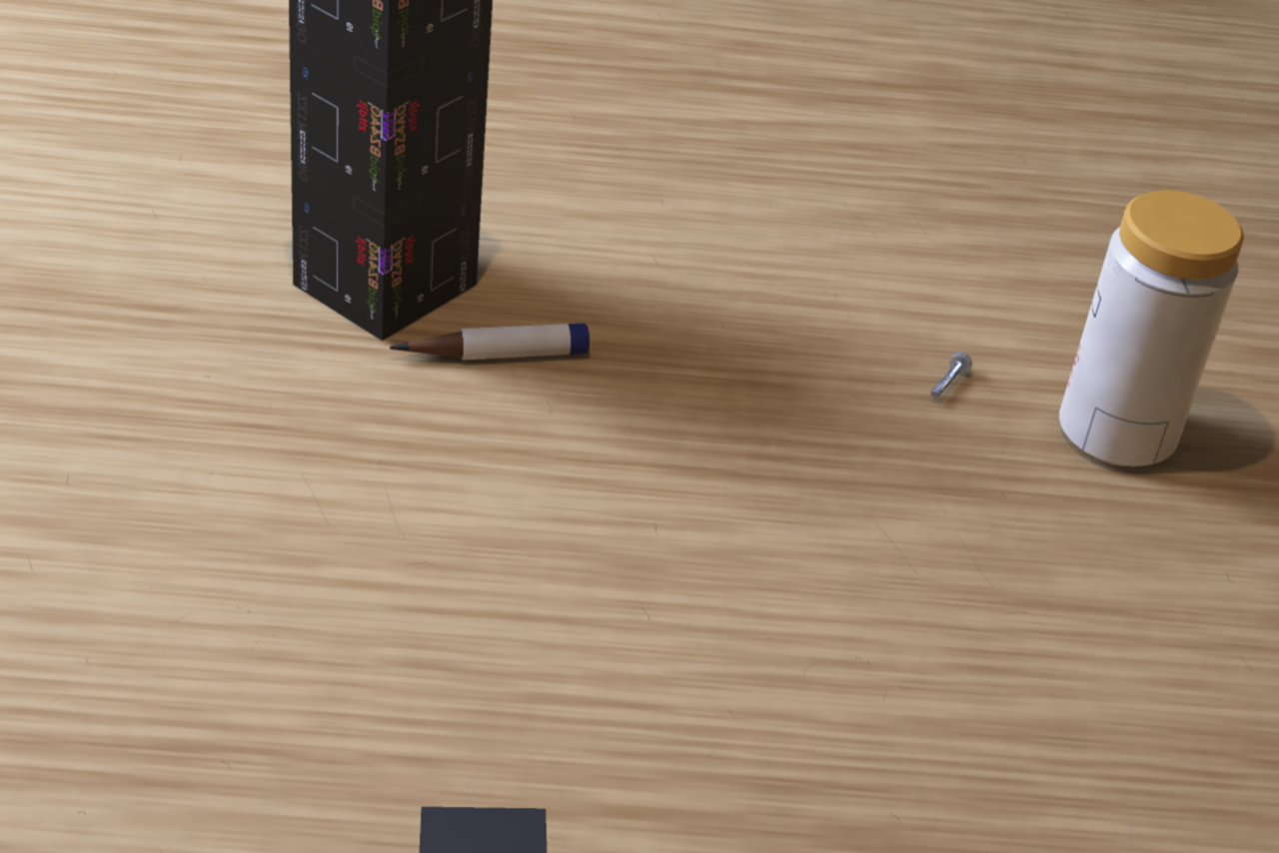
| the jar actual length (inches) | 5.6 |
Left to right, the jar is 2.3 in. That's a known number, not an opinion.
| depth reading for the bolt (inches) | 41.1 |
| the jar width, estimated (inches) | 2.3 |
